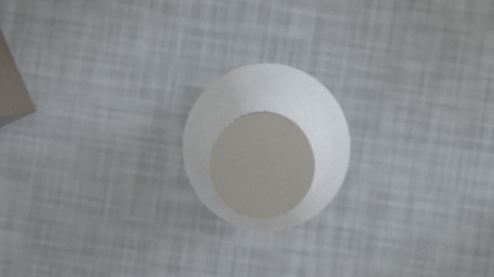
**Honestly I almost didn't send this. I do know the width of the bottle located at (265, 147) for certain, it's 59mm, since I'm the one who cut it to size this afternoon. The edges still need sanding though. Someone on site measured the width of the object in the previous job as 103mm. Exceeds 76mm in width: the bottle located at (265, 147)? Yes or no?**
no

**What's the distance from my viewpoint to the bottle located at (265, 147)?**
~354mm

